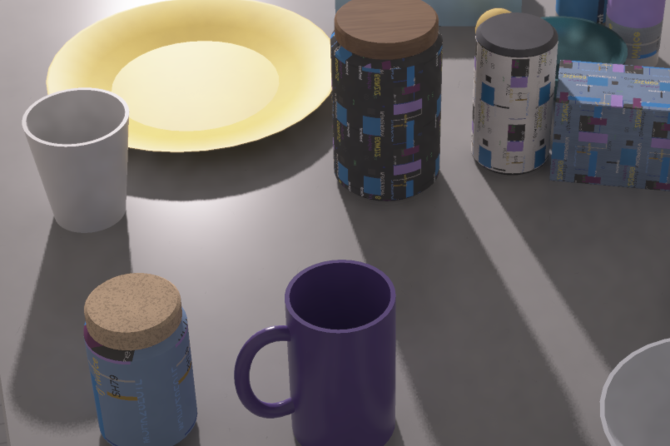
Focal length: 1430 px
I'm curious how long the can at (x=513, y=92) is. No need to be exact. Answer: Around 5 inches
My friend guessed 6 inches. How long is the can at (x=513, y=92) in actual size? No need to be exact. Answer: Around 5 inches
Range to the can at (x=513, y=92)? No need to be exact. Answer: Around 45 inches
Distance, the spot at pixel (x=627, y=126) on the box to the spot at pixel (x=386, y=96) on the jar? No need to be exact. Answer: Around 8 inches
